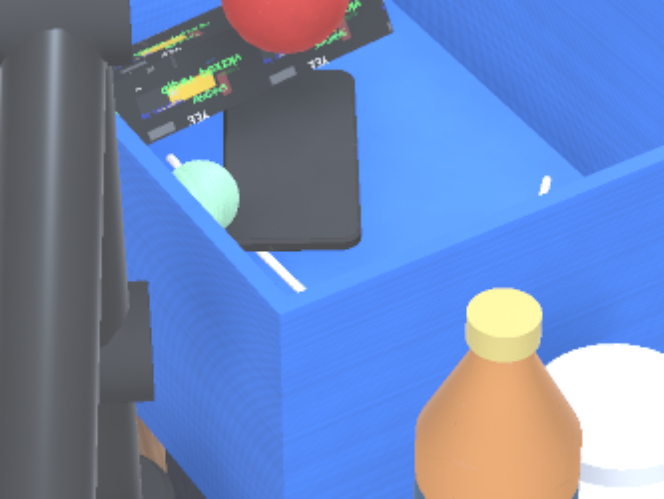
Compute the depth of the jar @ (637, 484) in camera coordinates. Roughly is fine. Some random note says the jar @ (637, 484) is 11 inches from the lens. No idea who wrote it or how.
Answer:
About 49 inches from the camera.
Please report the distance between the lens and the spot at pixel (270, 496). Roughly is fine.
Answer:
It's roughly 51 inches from the lens.
